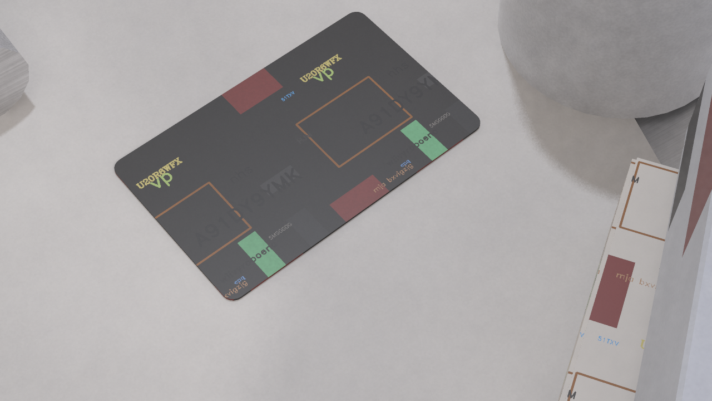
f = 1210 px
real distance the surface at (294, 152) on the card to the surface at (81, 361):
3 in
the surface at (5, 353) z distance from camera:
12 in
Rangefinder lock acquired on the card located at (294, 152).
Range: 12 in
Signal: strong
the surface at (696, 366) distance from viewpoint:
7 in
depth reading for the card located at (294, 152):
12 in
